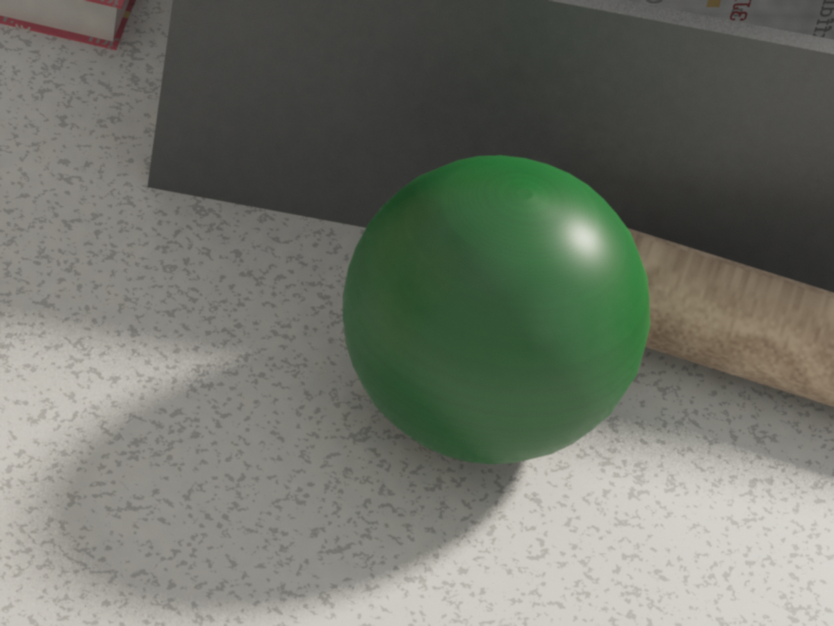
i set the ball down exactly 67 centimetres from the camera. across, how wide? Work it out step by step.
Depth = 67.0 cm (from the question)
Edge pixels: (353, 367), (638, 253)
Size in pixels = √((638 - 353)² + (367 - 253)²) = 307 px
Focal length ≈ 3090 px
True size = depth · size in pixels / focal length = 67.0 · 307 / 3090 = 6.7 cm
